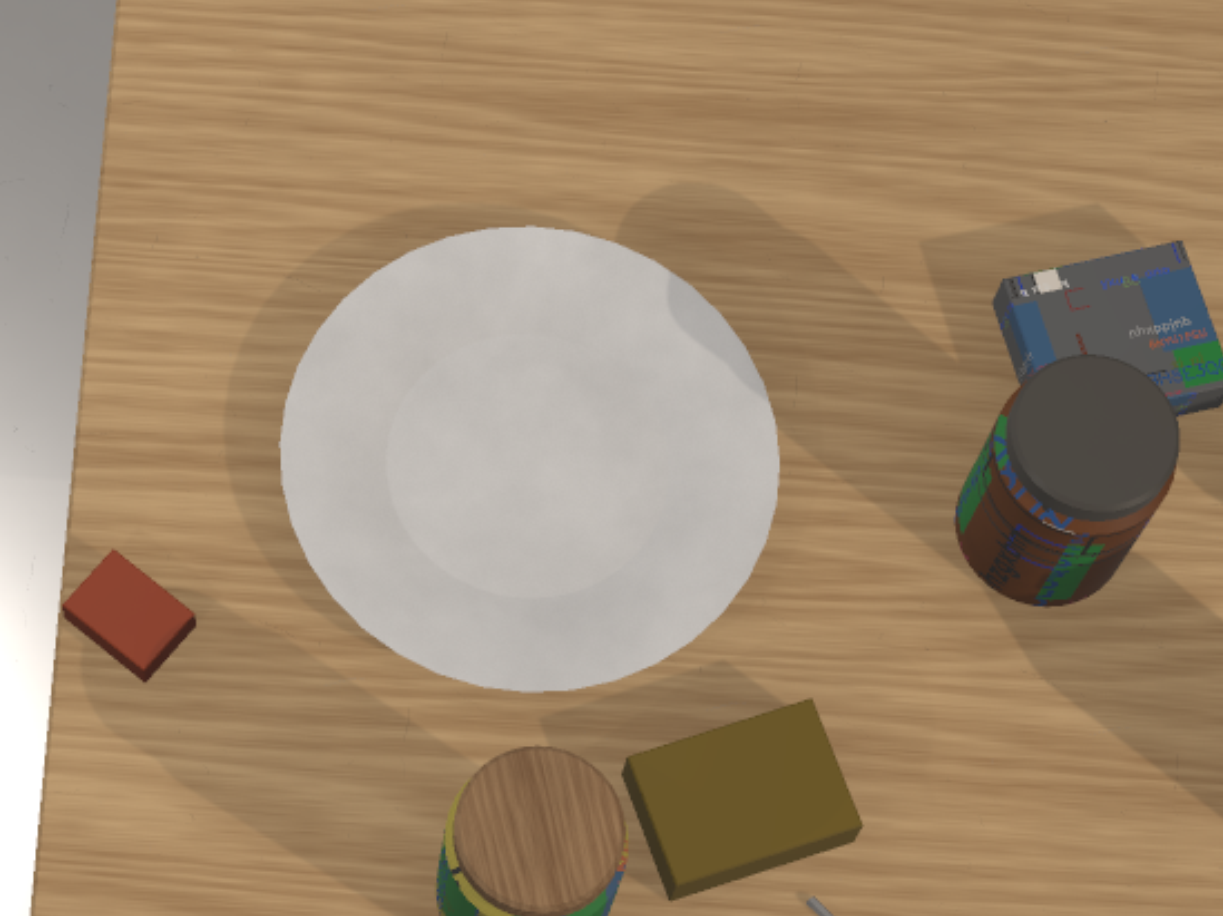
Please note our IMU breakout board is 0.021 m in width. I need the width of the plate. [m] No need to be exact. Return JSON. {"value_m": 0.2}
